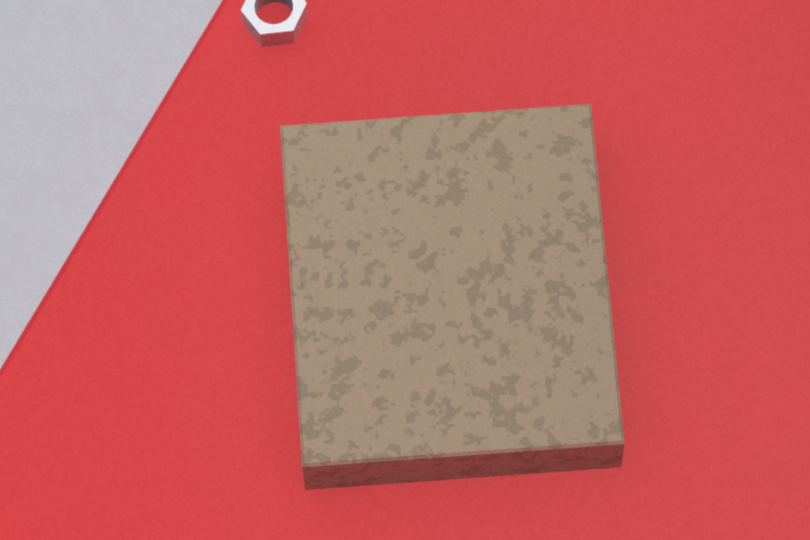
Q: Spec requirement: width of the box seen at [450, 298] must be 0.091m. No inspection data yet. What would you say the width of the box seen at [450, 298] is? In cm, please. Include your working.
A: Depth ≈ 94.6 cm
Edge pixels: (292, 307), (607, 285)
Span in pixels = √((607 - 292)² + (307 - 285)²) = 316 px
Focal length ≈ 3540 px
True span = depth × span in pixels / focal length = 94.6 × 316 / 3540 = 8.4 cm
